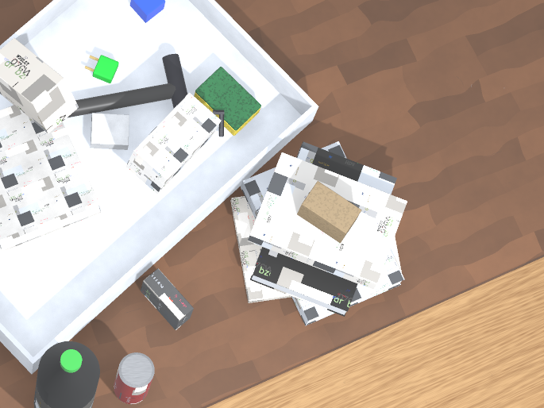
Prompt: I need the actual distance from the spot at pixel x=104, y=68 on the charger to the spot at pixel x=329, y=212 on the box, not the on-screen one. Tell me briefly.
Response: approx 0.45 metres

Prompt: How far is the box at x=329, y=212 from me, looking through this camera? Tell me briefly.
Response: 3.77 metres, roughly.

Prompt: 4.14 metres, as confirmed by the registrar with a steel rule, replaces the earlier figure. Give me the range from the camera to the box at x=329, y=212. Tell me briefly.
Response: You said it's 4.14 metres.

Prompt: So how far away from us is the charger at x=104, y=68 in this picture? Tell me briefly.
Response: The camera is 4.34 metres from the charger at x=104, y=68.

